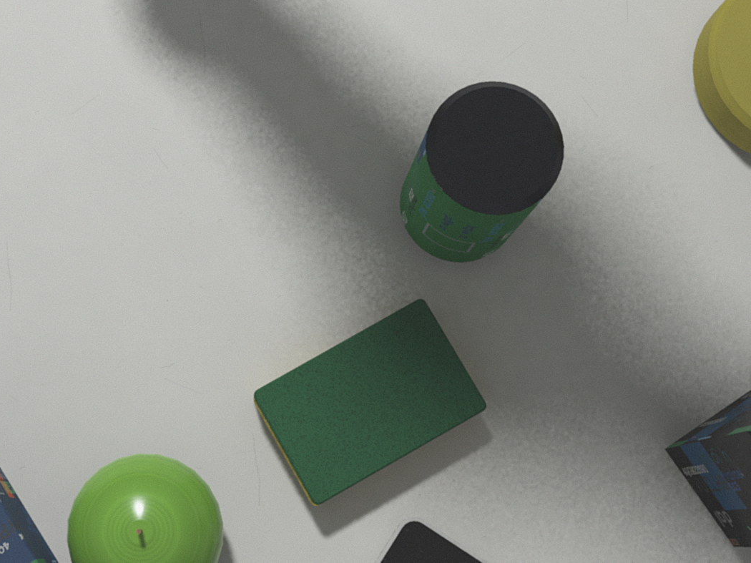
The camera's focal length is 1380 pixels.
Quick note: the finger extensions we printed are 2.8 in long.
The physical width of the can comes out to 2.5 in.
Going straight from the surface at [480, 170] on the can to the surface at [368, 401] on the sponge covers 5.7 in.
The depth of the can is 25.6 in.
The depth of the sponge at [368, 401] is 28.5 in.
